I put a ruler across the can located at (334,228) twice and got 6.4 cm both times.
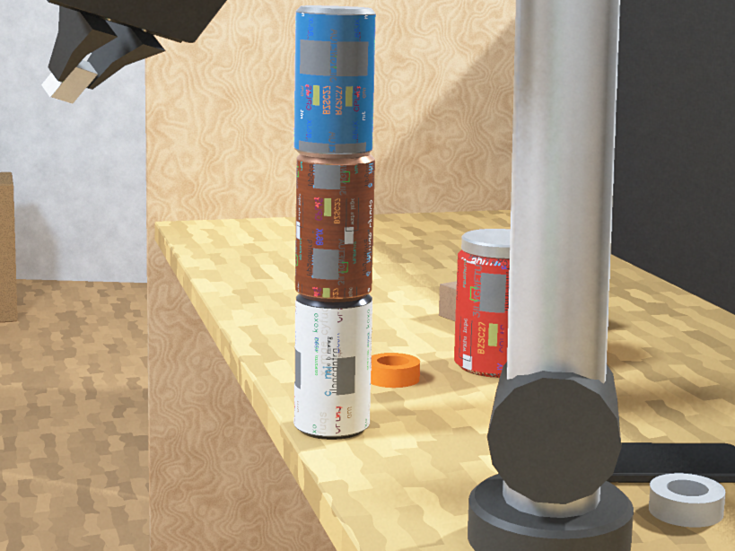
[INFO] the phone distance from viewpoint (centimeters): 105.6
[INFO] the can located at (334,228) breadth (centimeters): 6.4
